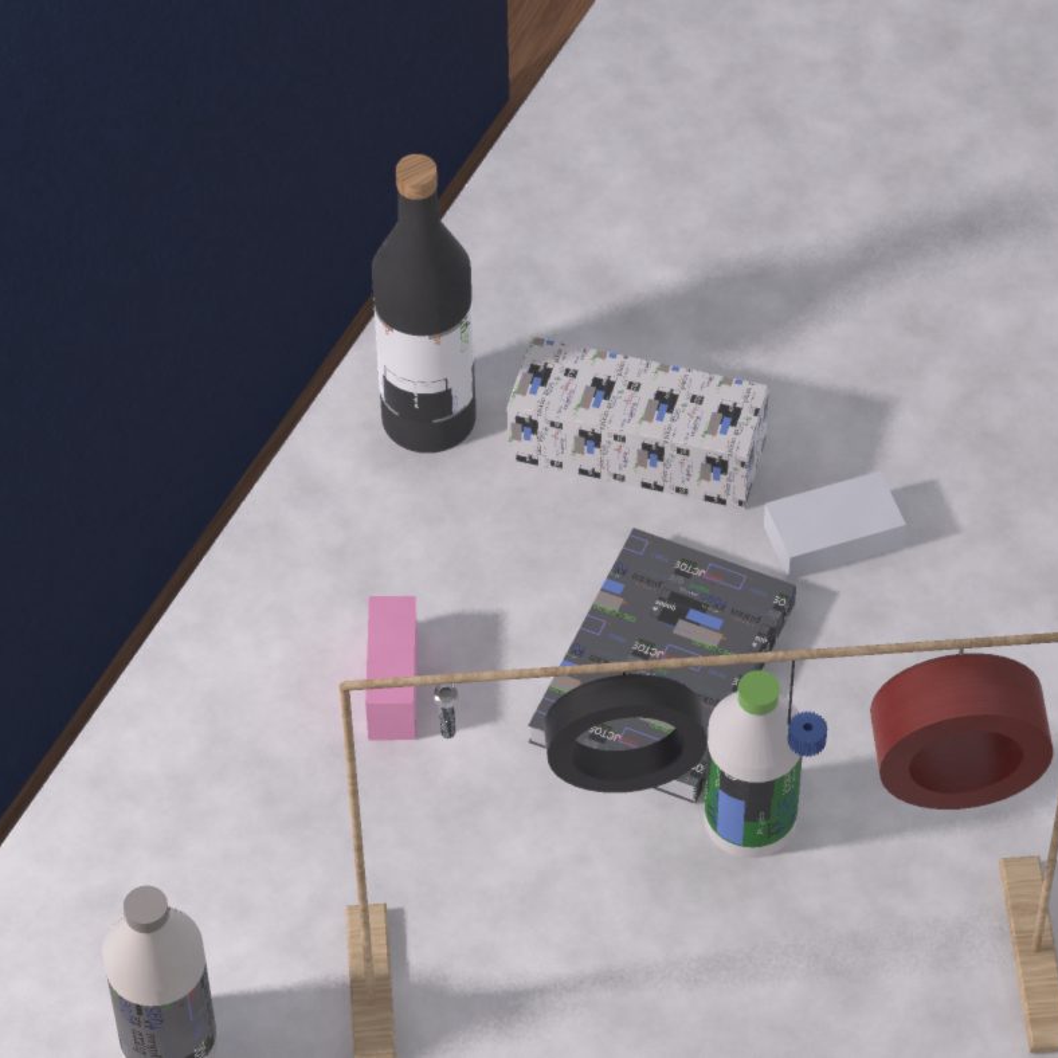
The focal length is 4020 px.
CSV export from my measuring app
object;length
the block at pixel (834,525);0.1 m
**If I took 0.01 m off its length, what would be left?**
0.09 m

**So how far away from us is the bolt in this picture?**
roughly 2.51 m

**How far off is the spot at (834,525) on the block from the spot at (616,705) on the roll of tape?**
roughly 0.57 m

